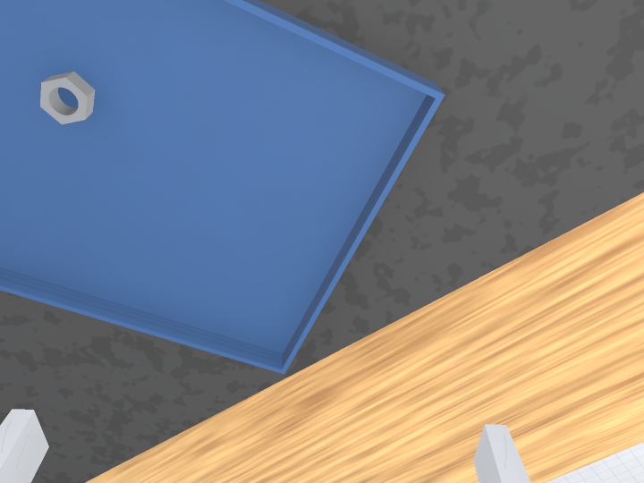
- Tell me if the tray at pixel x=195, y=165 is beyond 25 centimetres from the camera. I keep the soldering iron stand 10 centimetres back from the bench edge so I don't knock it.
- no
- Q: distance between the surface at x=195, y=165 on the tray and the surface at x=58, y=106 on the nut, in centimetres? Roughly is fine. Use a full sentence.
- The Euclidean distance from the surface at x=195, y=165 on the tray to the surface at x=58, y=106 on the nut measures 5 centimetres.
